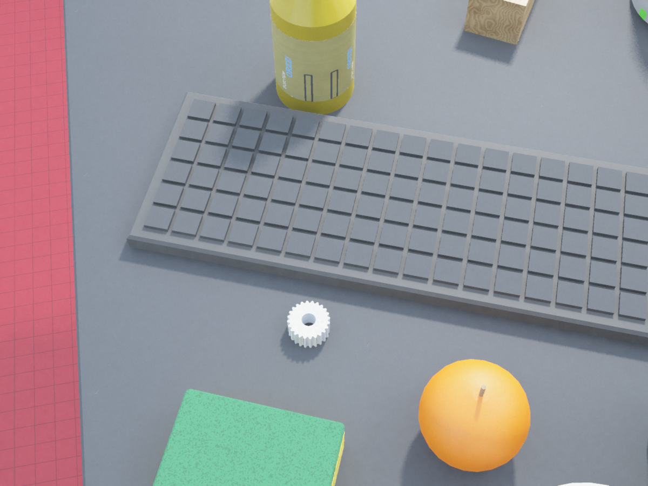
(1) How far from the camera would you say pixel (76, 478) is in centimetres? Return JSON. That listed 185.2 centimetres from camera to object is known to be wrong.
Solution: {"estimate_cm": 146.9}
